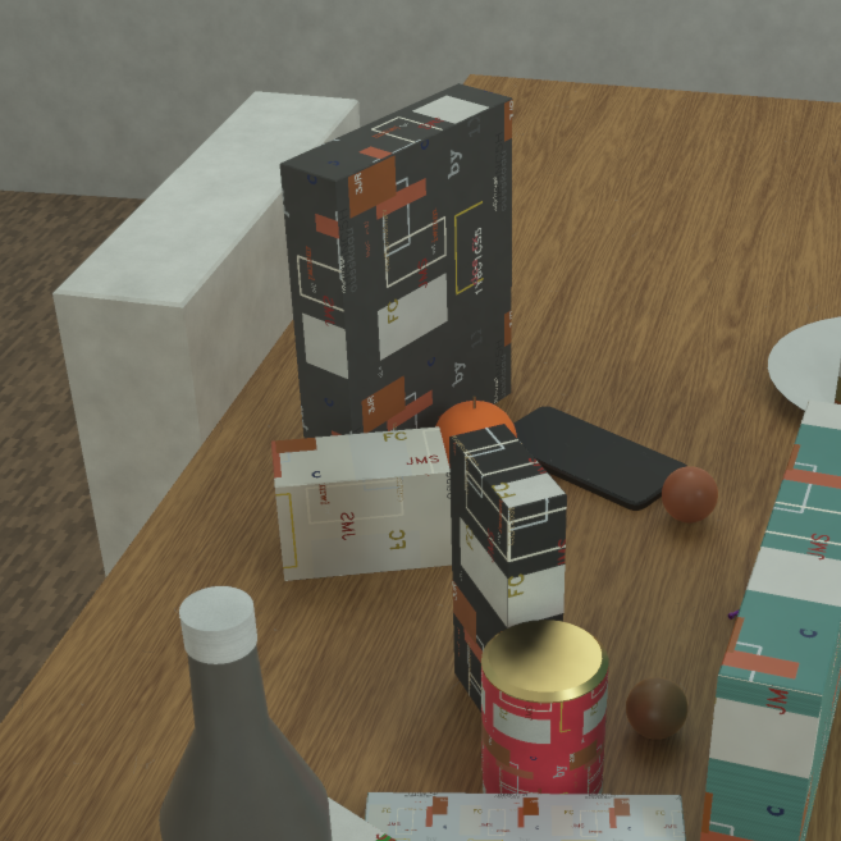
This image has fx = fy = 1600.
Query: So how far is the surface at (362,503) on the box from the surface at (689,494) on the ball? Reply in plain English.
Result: Straight-line distance, the surface at (362,503) on the box to the surface at (689,494) on the ball: 9.7 inches.
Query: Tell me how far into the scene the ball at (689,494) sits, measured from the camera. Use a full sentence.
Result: The depth of the ball at (689,494) is 47 inches.
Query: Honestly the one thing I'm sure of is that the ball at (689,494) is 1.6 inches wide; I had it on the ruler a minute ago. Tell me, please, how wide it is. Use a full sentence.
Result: For the ball at (689,494), the width is 1.6 inches.
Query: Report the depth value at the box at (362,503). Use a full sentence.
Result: Relative to the camera, the box at (362,503) sits at a depth of 44.2 inches.
